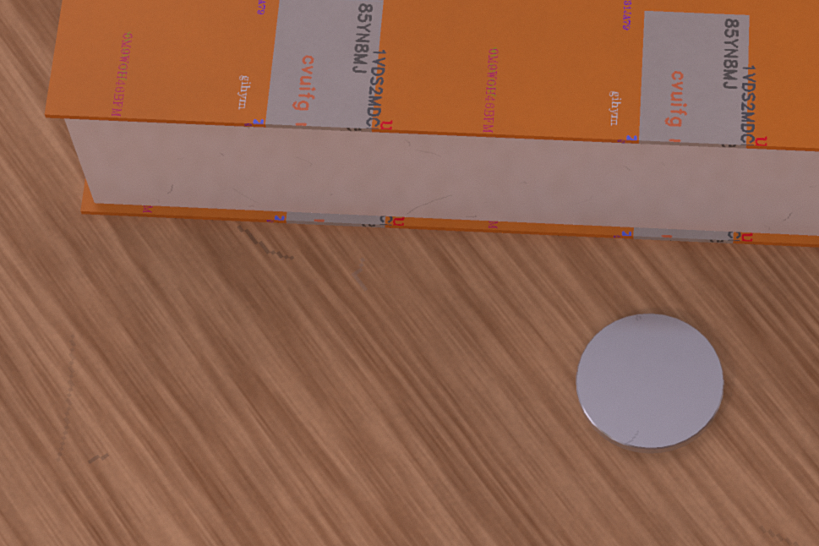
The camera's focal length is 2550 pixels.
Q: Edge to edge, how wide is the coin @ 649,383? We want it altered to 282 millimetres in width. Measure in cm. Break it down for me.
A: Depth ≈ 37.8 cm
Edge pixels: (576, 383), (723, 383)
Size in the image = 723 − 576 = 147 px
Physical size = depth × size in the image ÷ focal length = 37.8 × 147 ÷ 2550 = 2.2 cm
